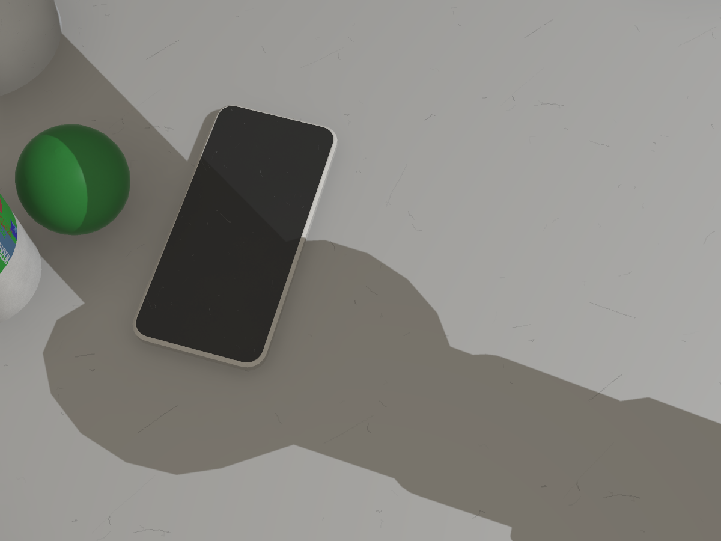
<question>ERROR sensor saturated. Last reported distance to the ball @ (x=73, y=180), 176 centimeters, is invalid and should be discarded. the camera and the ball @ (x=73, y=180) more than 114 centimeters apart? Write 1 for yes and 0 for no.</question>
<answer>0</answer>
